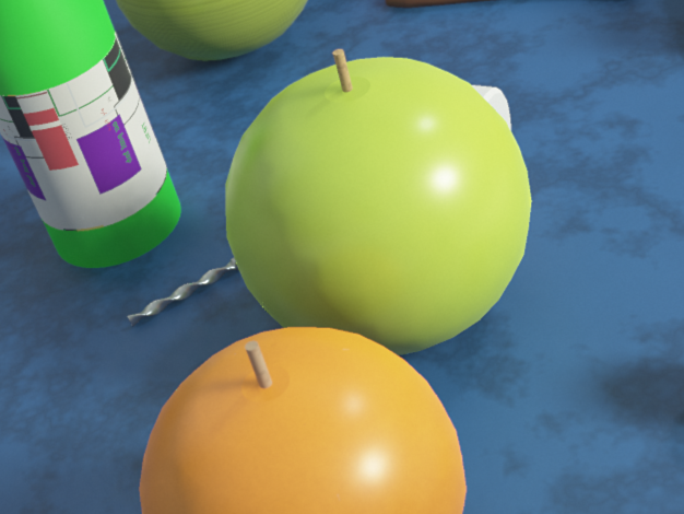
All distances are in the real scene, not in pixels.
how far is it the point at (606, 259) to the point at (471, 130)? approximately 0.07 m
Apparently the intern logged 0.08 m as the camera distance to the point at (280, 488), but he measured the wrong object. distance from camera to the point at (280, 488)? approximately 0.21 m
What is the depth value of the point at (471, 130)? approximately 0.28 m
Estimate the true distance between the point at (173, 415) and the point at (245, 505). approximately 0.03 m
